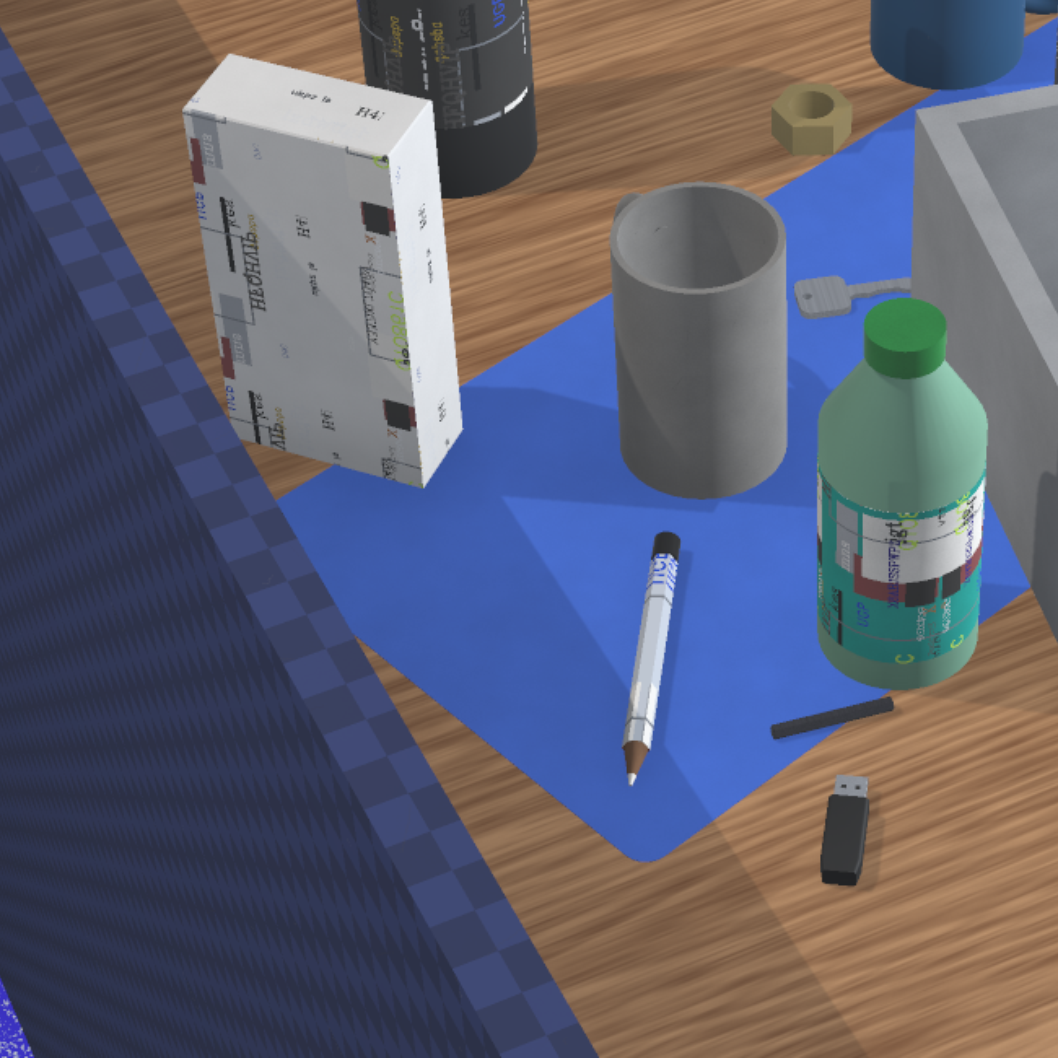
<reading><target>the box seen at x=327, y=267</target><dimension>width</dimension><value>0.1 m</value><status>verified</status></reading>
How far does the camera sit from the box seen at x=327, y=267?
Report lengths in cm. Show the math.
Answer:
Real size = 10.0 cm (from the question)
Endpoints: (208, 281), (446, 259)
Size in pixels = sqrt((446 - 208)**2 + (281 - 259)**2) = 239 px
Focal length ~ 3420 px
Depth = focal length * real size / size in pixels = 3420 * 10.0 / 239 = 143.1 cm
